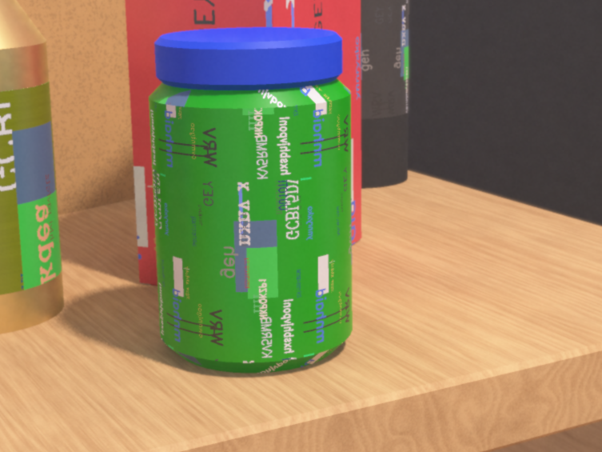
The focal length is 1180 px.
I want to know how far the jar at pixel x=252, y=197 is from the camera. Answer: 14.7 inches.
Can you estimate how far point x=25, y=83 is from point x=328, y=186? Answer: 4.8 inches.
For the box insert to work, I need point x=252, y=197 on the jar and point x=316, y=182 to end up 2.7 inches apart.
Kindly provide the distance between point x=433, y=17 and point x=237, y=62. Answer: 108.6 inches.
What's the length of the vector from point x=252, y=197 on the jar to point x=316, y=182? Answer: 0.9 inches.
